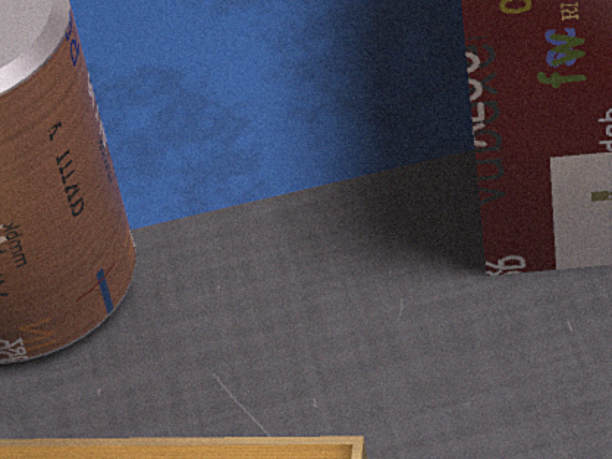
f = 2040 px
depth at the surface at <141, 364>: 24.6 inches
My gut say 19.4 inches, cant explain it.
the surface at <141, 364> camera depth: 24.6 inches
